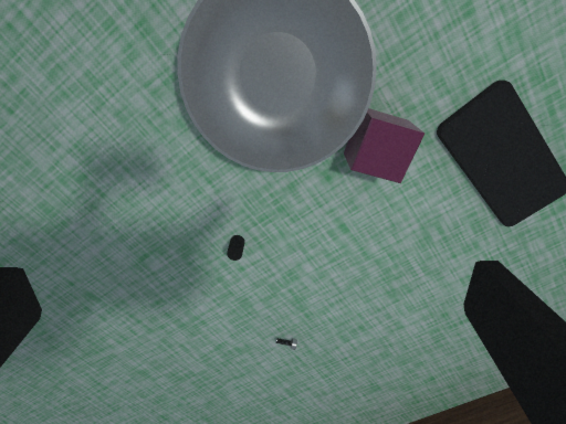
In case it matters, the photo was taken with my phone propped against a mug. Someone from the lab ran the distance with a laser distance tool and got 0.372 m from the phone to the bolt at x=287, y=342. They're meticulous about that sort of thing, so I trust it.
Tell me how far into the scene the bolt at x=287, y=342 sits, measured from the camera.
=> 0.372 m
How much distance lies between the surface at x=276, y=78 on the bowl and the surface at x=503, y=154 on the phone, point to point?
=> 0.185 m
